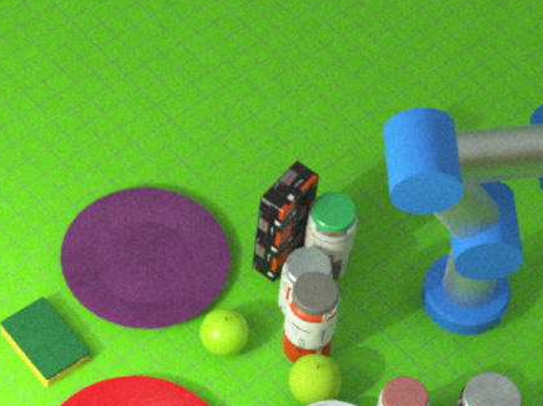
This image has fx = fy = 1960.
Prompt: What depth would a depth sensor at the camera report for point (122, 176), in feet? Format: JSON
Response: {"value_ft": 9.6}

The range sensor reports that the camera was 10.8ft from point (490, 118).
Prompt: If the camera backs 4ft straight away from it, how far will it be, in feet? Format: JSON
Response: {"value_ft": 14.8}

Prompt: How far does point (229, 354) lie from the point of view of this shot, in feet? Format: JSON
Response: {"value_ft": 9.7}

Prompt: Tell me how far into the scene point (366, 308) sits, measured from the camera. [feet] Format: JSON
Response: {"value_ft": 10}

